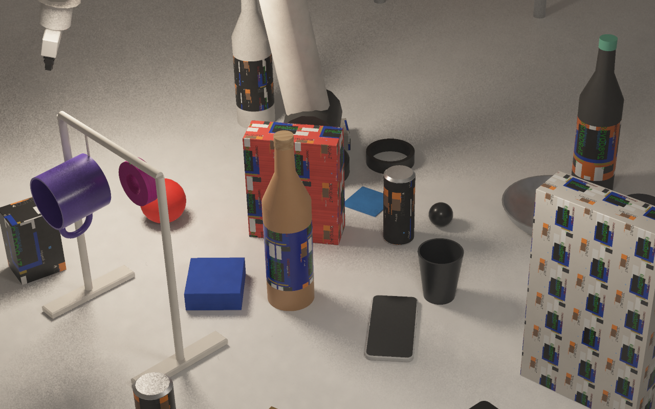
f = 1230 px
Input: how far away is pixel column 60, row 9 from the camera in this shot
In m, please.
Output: 2.1 m
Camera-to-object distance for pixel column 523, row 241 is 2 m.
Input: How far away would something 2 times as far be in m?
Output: 4 m
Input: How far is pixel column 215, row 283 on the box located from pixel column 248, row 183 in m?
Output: 0.2 m
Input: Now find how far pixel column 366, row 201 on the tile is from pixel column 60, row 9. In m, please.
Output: 0.6 m
